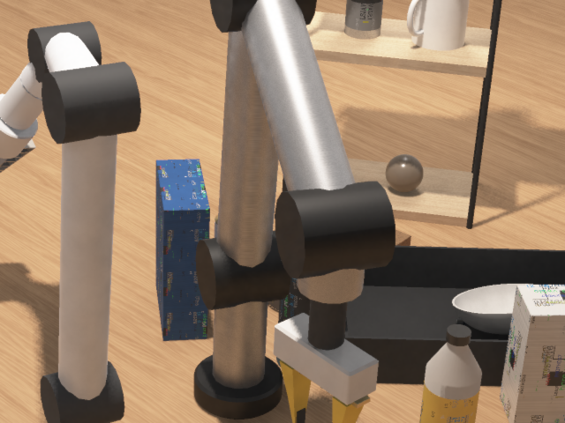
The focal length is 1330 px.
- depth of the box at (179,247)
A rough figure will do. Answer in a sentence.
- The camera is 1.9 m from the box at (179,247).
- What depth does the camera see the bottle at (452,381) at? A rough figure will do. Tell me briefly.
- Roughly 1.6 m from the viewpoint.
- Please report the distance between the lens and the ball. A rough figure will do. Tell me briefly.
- Around 2.3 m.
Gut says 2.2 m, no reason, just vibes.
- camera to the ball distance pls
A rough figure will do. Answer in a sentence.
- That's 2.3 m.
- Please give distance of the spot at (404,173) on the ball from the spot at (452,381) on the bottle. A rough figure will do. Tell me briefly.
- roughly 0.7 m
